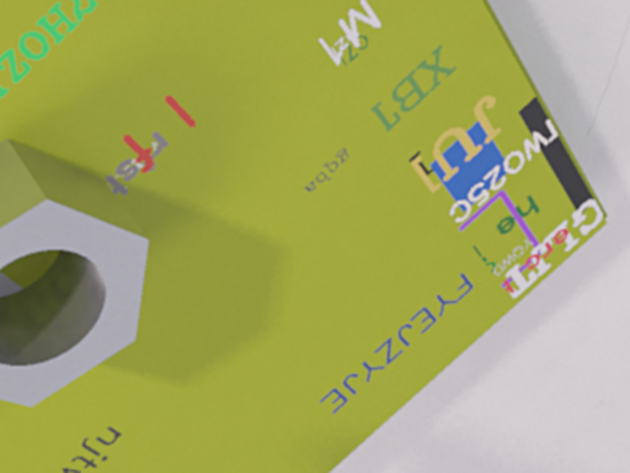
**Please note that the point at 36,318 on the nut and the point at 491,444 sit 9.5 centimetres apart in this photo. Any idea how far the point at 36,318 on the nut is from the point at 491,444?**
9.5 centimetres

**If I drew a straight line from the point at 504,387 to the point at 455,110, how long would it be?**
roughly 6.3 centimetres

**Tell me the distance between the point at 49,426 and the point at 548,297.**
roughly 7.6 centimetres

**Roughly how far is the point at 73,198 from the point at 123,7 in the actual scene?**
roughly 1.6 centimetres

